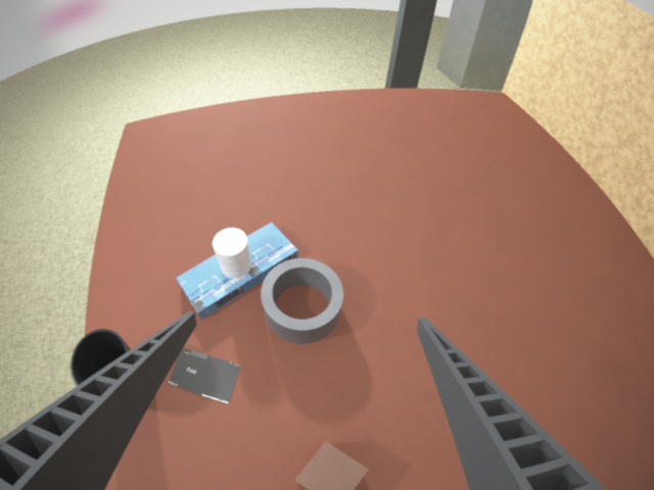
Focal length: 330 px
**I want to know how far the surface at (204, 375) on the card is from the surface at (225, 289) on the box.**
Roughly 120 millimetres.

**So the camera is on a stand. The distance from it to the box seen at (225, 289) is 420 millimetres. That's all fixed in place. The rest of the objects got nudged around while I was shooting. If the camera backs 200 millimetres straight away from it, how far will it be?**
620 millimetres.

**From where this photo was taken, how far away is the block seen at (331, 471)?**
Roughly 272 millimetres.

